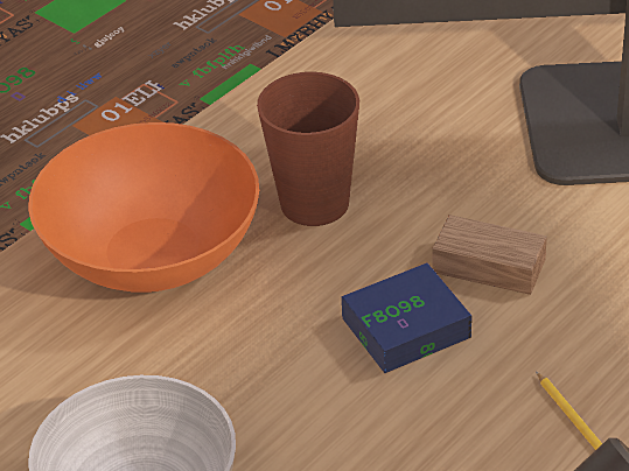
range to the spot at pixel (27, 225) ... 271 cm.
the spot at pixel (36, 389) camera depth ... 145 cm.
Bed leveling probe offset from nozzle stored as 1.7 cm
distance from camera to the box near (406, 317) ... 146 cm.
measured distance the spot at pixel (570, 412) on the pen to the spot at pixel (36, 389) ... 42 cm.
